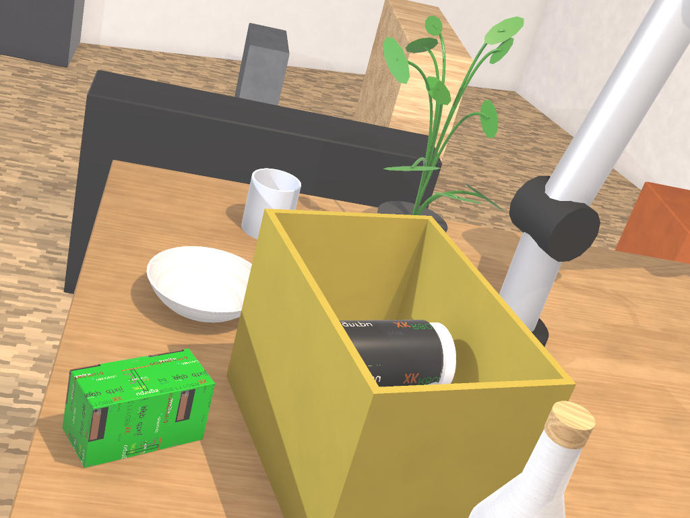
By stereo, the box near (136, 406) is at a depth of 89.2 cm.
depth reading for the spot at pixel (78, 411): 89.4 cm
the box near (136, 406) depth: 89.2 cm
